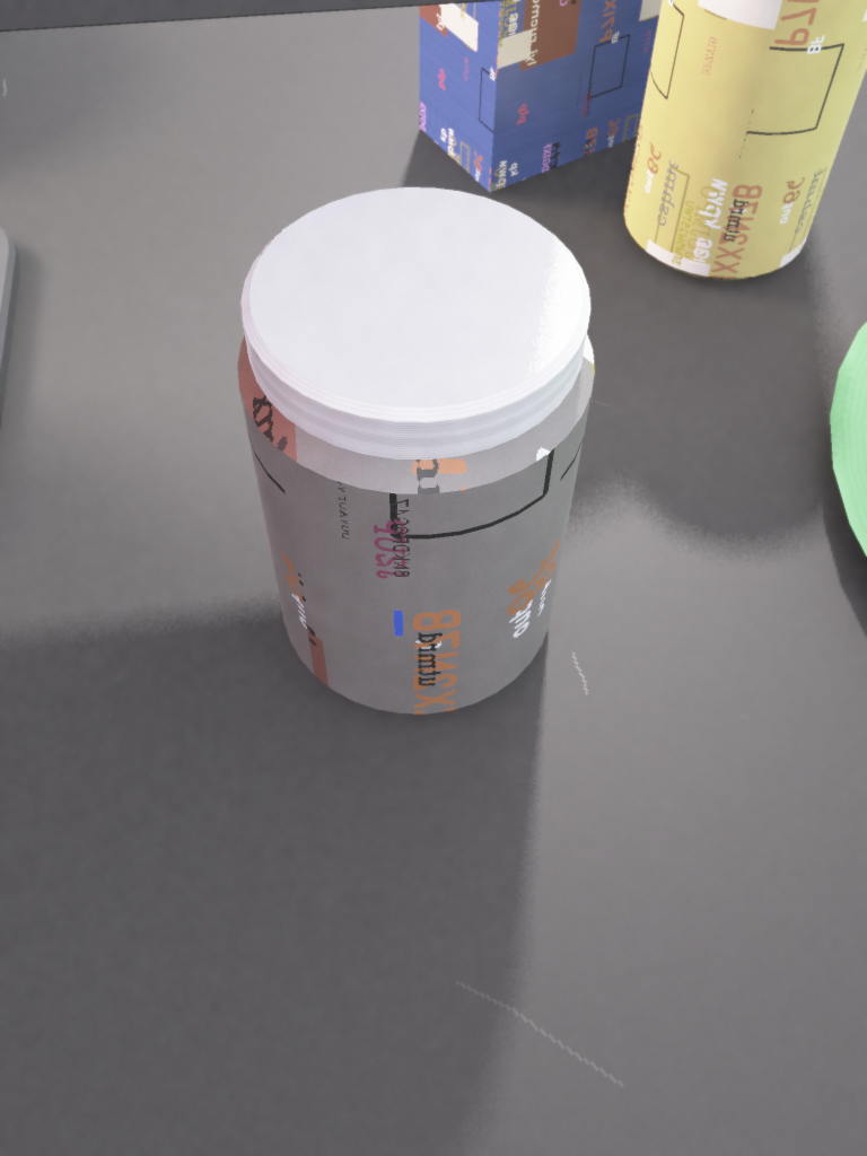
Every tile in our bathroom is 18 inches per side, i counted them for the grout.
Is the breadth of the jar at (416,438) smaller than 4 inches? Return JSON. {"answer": true}
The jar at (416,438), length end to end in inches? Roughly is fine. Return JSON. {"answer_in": 5}
